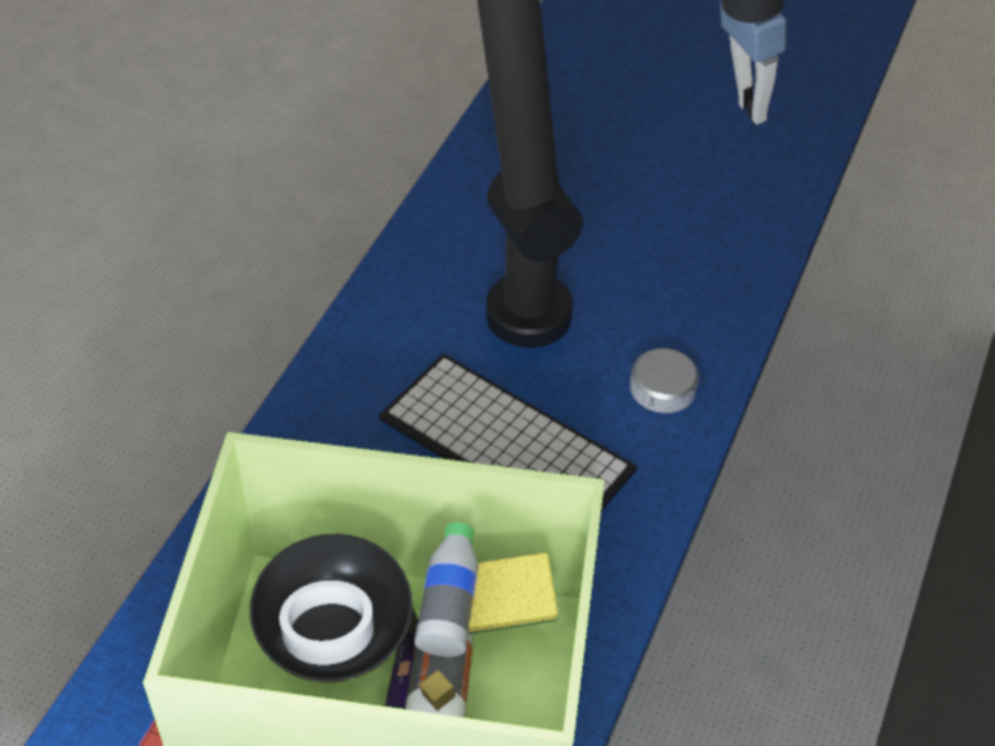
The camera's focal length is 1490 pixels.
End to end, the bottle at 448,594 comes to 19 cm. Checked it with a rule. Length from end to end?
19 cm
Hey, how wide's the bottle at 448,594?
7 cm
